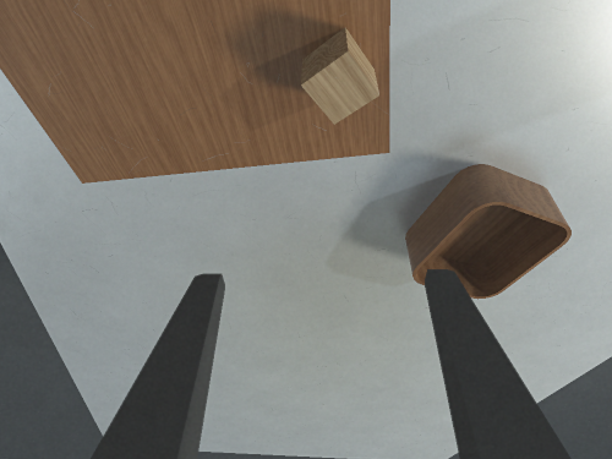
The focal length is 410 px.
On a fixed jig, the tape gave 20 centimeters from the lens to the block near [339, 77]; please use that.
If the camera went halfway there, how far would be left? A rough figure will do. It works out to 10 centimeters.
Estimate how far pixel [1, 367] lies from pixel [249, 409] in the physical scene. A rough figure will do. I get 241 centimeters.
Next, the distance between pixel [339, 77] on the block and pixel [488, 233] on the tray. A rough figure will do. 19 centimeters
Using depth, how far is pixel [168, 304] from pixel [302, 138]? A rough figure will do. It comes to 24 centimeters.
